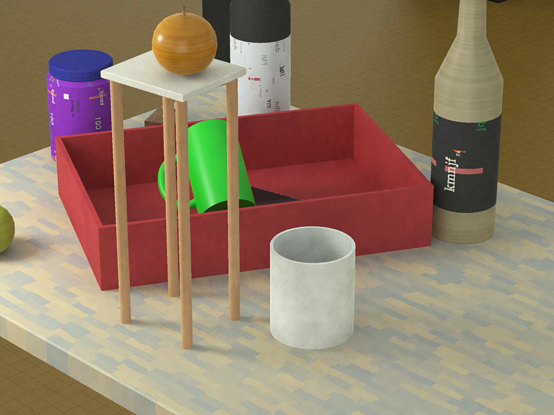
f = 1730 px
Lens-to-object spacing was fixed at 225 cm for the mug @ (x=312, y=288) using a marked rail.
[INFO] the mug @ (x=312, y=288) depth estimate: 225 cm.
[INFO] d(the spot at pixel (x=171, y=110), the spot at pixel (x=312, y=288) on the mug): 30 cm.
